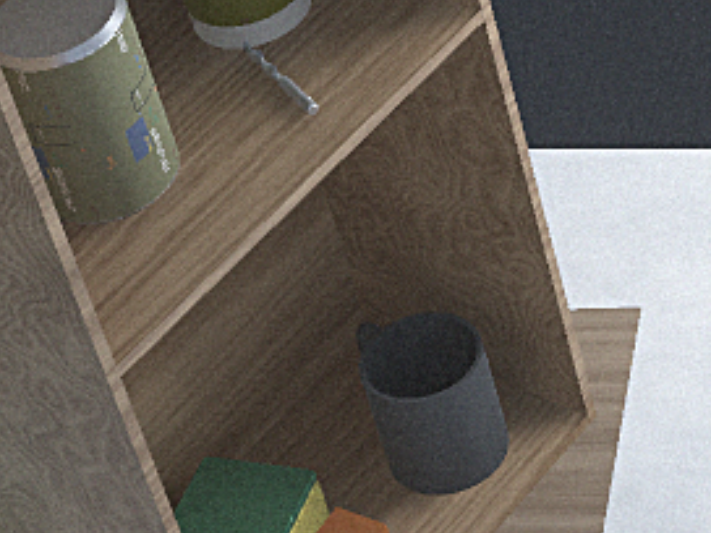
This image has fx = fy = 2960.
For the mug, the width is 0.07 meters.
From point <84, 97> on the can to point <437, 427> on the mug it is 0.36 meters.
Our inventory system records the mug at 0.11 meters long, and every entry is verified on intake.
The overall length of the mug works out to 0.11 meters.
